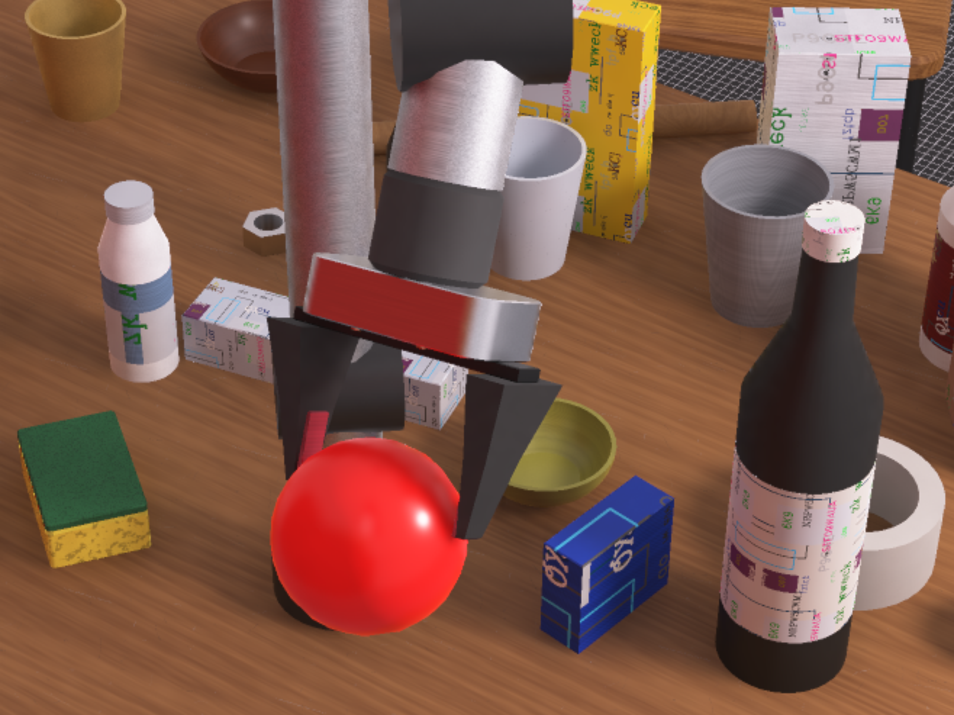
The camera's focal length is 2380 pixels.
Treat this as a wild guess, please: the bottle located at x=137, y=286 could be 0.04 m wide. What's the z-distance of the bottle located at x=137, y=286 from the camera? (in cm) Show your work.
Physical span ≈ 4.4 cm
Opposite edges: (101, 285), (172, 278)
Apparent span = sqrt((172 - 101)^2 + (285 - 278)^2) = 71 px
Depth = focal length * physical span / apparent span = 2380 * 4.4 / 71 = 147.5 cm
